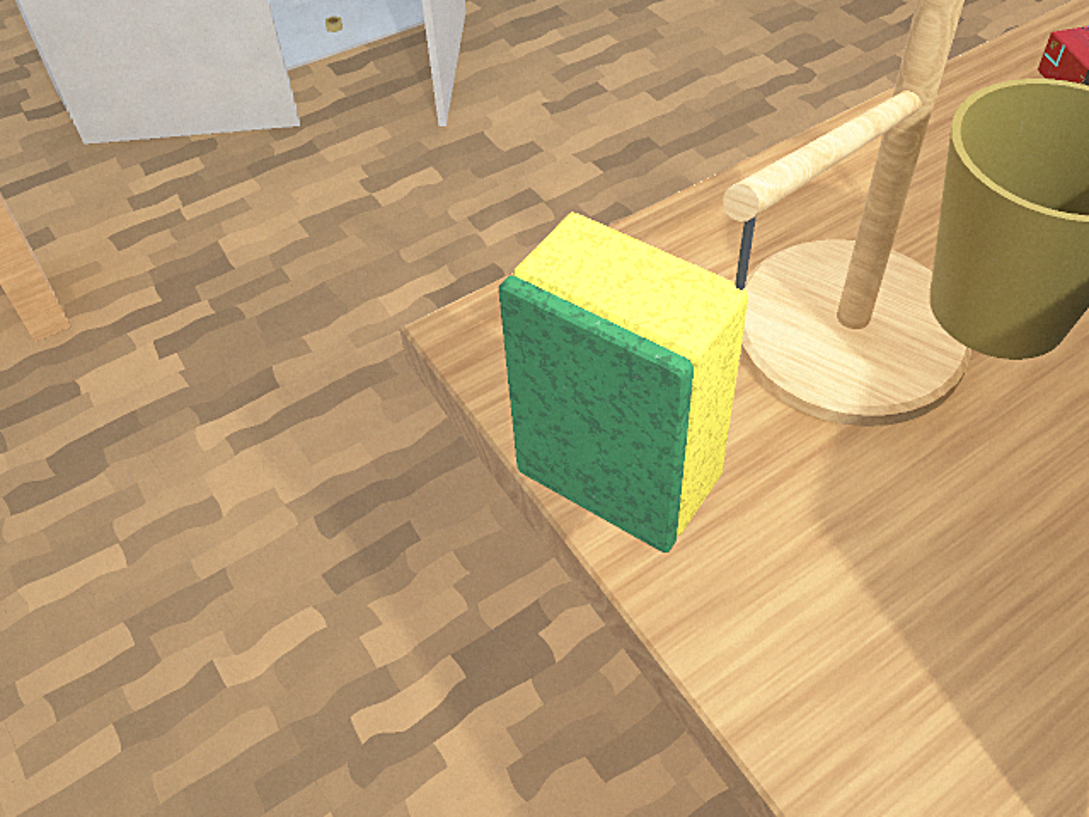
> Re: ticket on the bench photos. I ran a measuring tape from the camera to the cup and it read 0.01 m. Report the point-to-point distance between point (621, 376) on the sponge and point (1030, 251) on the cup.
0.158 m
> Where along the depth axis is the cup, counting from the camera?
I think there's been a mix-up: it looks like 0.351 m, not 0.01 m.
